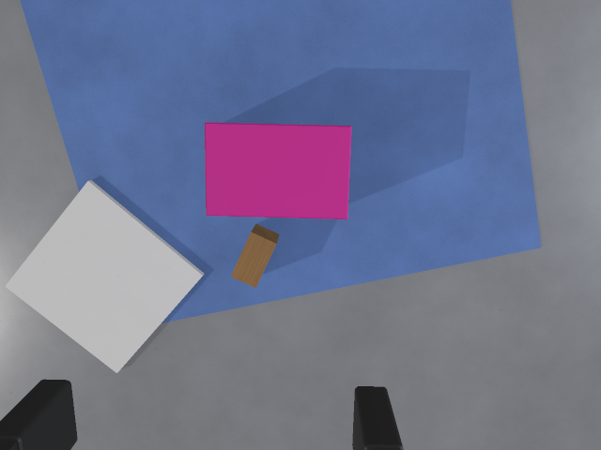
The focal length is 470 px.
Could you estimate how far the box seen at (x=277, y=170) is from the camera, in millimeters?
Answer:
~270 mm.
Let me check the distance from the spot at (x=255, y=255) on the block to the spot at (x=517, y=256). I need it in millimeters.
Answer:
~181 mm.
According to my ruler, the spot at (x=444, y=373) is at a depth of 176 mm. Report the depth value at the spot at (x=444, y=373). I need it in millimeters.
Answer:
176 mm.
